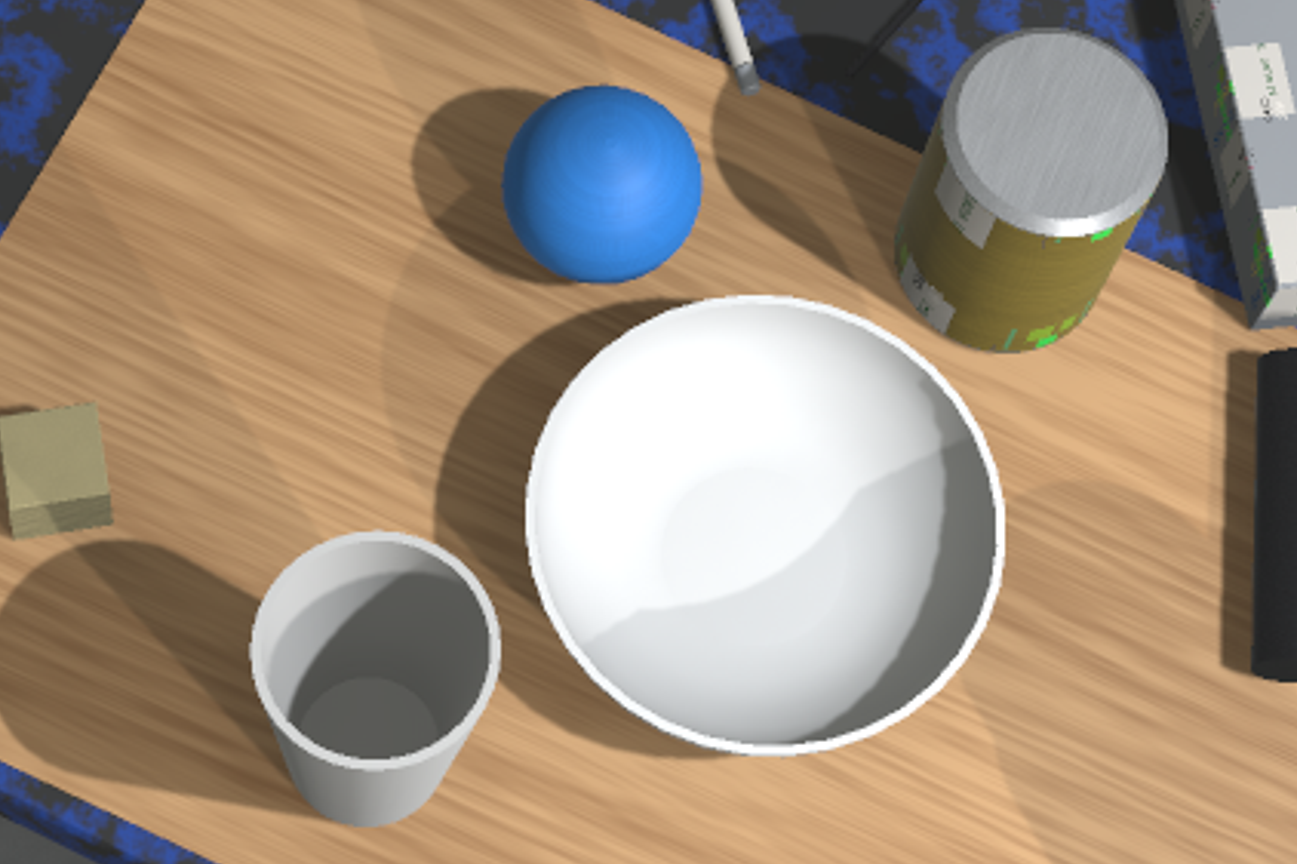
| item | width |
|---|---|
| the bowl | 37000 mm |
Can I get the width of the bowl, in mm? It looks closer to 154 mm, so I'd double-check that 37000 mm.
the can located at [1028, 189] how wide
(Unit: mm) 72 mm.
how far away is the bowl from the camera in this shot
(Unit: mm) 1219 mm.
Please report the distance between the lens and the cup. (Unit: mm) 1173 mm.
